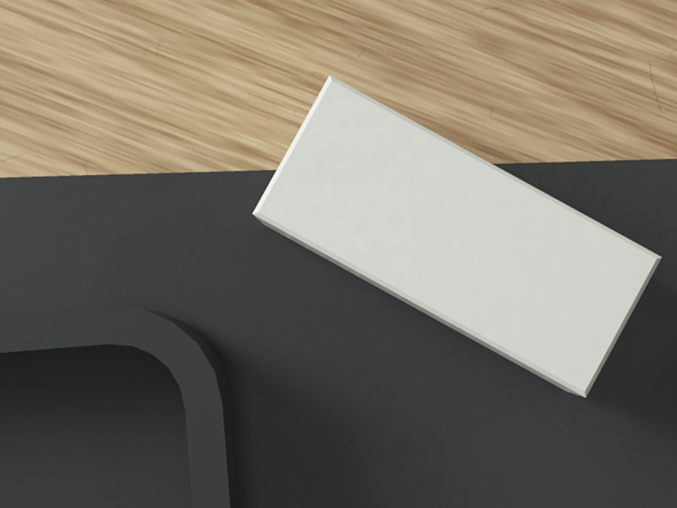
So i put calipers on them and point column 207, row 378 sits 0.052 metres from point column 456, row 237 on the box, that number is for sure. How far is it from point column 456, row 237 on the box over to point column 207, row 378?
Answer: 0.052 metres.
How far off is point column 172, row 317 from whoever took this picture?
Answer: Roughly 0.292 metres.
